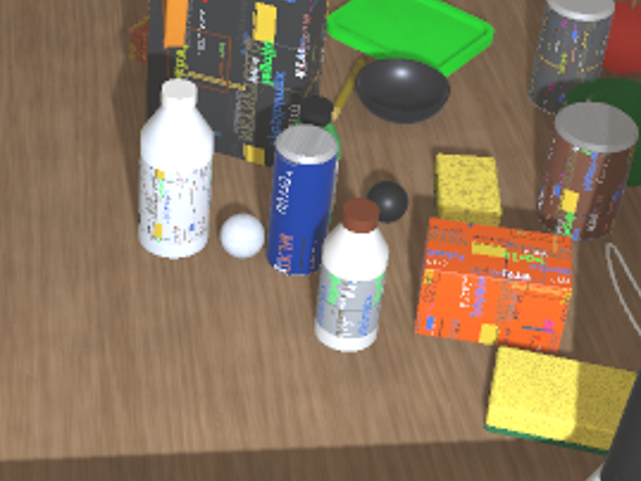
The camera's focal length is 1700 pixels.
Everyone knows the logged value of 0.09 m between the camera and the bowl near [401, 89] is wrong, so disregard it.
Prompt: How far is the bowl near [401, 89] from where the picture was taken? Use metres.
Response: 1.73 m.

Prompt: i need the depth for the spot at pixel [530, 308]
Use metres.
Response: 1.43 m.

